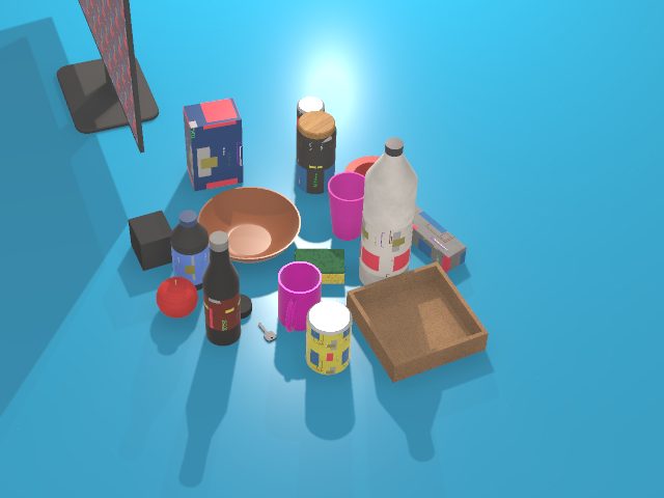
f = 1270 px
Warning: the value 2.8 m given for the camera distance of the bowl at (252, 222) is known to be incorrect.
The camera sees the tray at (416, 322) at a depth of 2.2 m.
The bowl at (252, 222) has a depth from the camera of 2.35 m.
